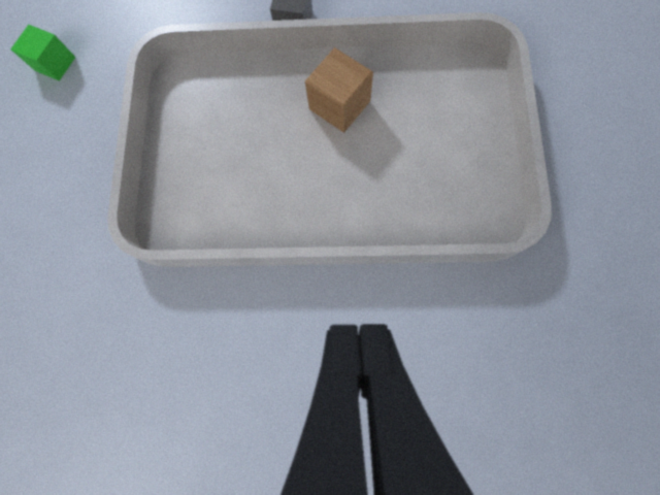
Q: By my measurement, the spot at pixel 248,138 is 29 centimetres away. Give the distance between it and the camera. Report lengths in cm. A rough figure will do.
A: 29
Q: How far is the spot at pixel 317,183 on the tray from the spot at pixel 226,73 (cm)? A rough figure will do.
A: 11
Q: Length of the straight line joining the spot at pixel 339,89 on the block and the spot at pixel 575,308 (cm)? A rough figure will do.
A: 21
